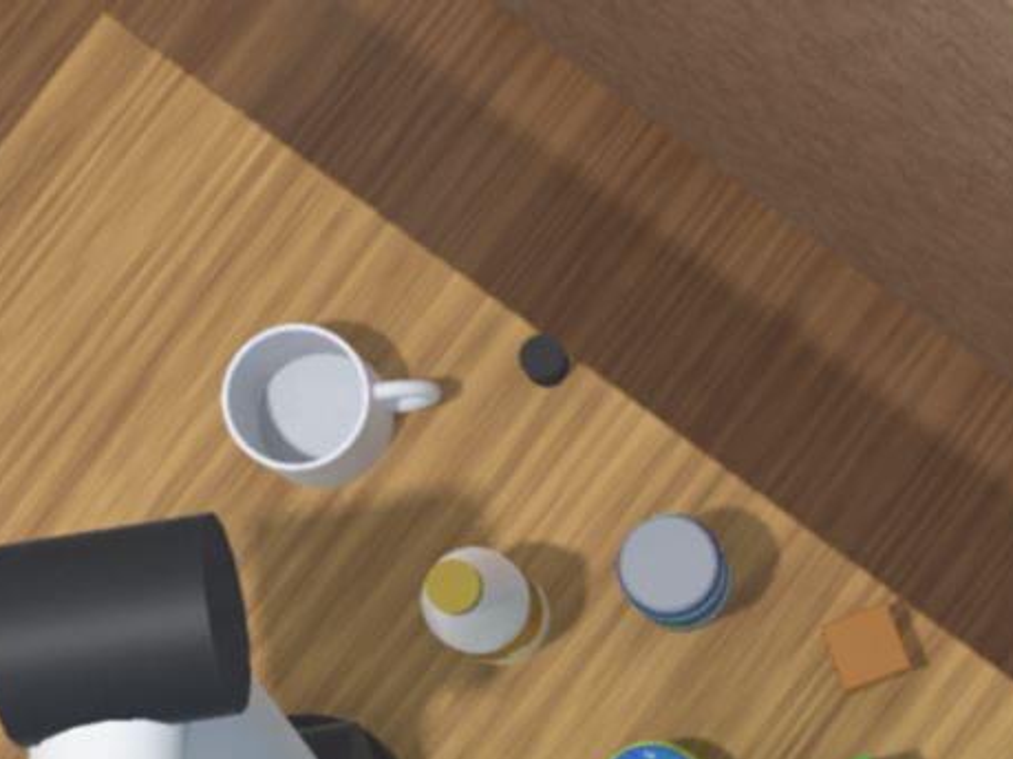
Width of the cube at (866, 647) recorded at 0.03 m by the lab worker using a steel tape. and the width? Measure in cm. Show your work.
Actual span ≈ 3.0 cm (your figure)
Answer: 3.0 cm
